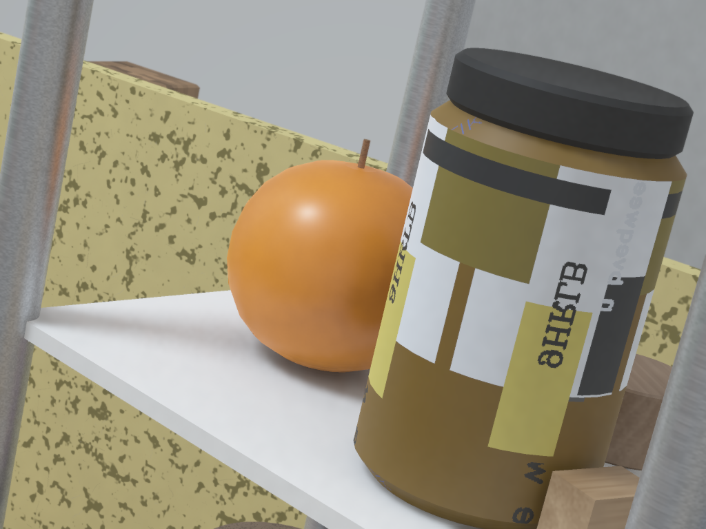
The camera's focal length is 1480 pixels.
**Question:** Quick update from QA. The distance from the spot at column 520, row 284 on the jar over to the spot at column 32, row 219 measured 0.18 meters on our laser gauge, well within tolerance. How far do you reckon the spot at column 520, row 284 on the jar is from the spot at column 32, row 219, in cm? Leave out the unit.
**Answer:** 18

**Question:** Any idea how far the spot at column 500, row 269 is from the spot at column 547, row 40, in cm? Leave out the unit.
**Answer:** 441.2

